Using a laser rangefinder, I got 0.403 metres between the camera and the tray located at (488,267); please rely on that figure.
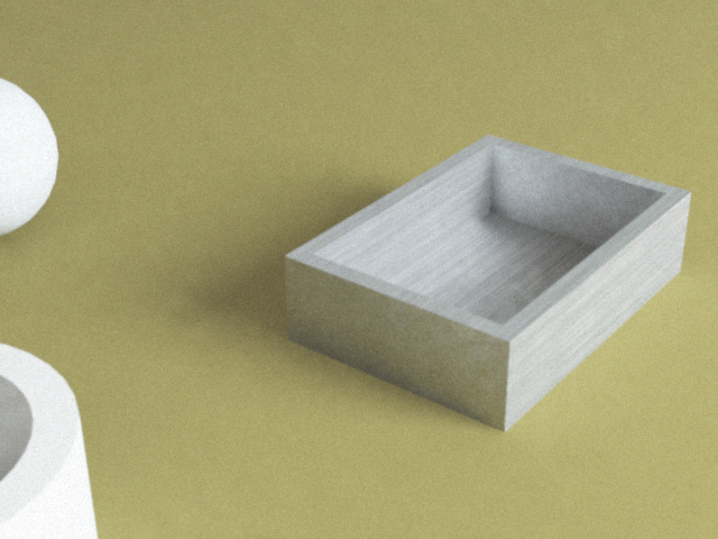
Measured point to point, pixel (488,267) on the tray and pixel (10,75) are 0.272 metres apart.
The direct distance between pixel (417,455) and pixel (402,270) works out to 0.092 metres.
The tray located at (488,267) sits 0.403 metres from the camera.
